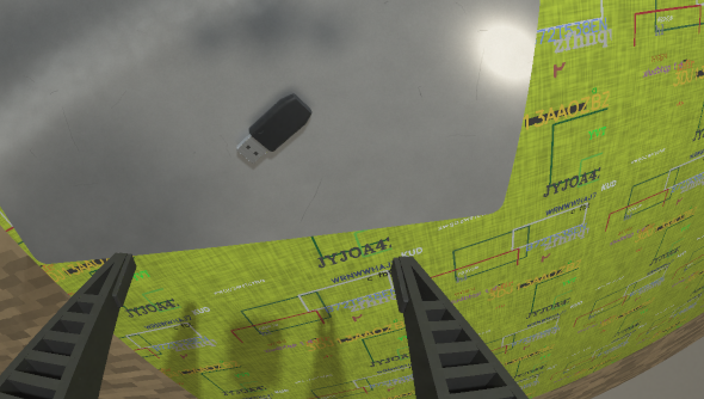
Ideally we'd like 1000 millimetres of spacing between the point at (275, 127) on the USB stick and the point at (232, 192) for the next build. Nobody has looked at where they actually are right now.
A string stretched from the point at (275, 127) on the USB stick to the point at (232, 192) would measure 52 millimetres.
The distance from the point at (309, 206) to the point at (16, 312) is 2044 millimetres.
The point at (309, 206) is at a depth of 227 millimetres.
